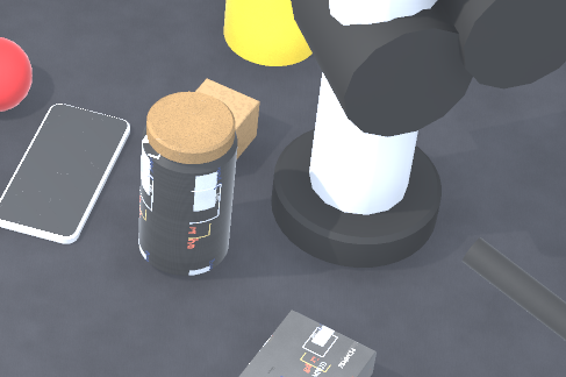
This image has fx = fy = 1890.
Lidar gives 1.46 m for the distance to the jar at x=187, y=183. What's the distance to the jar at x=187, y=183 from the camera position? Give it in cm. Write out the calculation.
Distance ≈ 146.0 cm (given)
No estimate is needed, so the answer is 146.0 cm.
